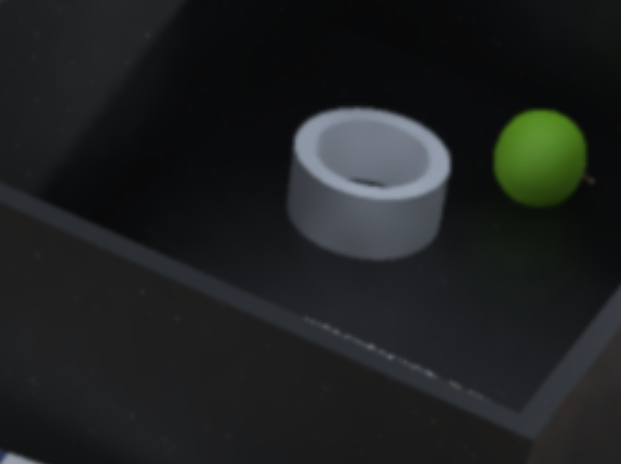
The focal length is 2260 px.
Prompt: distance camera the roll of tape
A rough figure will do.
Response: 1.5 m

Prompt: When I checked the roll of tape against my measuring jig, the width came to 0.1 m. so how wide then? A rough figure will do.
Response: 0.1 m

